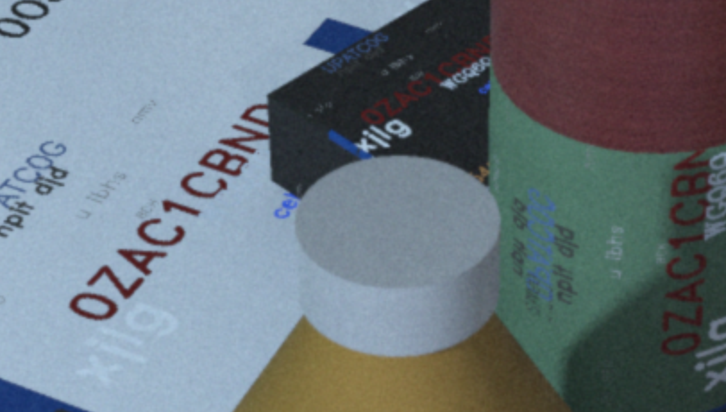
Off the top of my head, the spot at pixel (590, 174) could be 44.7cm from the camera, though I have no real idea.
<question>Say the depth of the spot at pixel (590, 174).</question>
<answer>52.9cm</answer>
